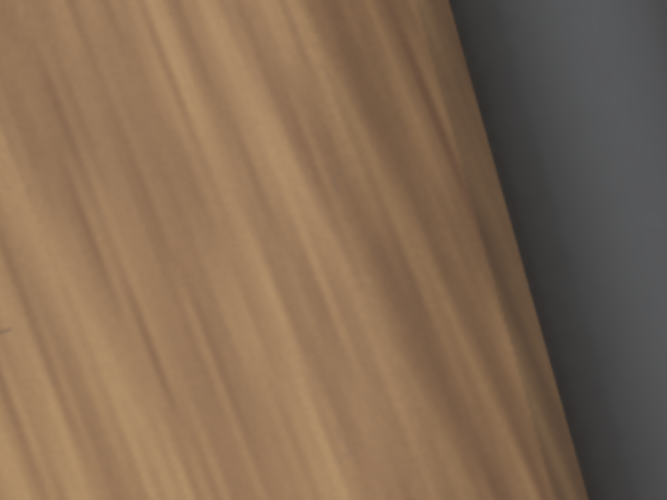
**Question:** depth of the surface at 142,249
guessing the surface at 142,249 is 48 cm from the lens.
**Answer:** 57.4 cm

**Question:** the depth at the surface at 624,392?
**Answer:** 54.4 cm

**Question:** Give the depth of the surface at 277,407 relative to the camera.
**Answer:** 56.8 cm

